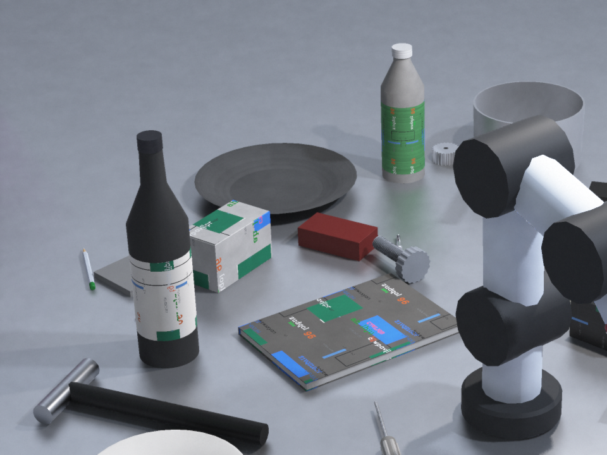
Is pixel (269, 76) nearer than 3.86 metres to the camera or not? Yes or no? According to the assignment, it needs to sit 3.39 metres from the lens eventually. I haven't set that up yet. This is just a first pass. yes
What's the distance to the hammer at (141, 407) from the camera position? In camera coordinates, the hammer at (141, 407) has a depth of 1.86 metres.
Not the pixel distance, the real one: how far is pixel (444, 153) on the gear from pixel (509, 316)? Measured point to point, pixel (444, 153) on the gear and pixel (509, 316) are 0.74 metres apart.
